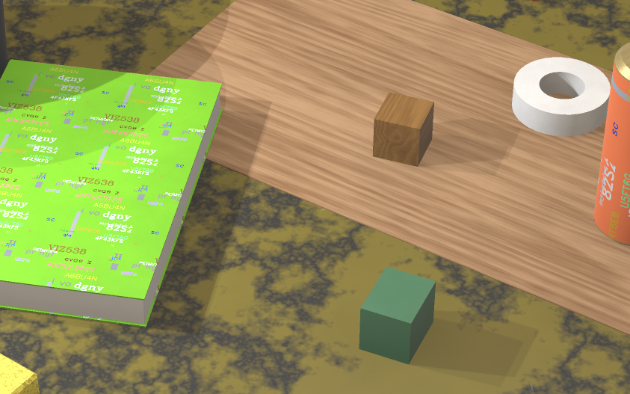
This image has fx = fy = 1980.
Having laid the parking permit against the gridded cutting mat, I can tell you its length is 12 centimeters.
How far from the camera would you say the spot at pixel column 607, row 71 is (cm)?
roughly 143.8 cm
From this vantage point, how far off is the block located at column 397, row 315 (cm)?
roughly 118.9 cm
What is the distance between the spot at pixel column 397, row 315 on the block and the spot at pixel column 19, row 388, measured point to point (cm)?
roughly 23 cm
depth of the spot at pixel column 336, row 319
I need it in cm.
roughly 123.6 cm
